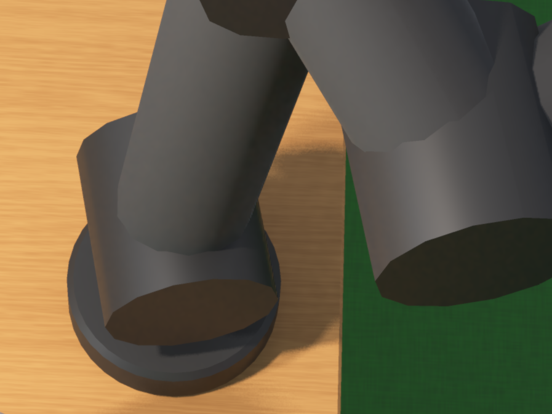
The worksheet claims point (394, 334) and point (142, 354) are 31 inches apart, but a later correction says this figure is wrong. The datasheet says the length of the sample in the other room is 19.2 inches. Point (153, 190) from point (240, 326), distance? 6 inches
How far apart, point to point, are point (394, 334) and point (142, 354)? 38.3 inches
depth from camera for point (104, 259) 50.4 inches
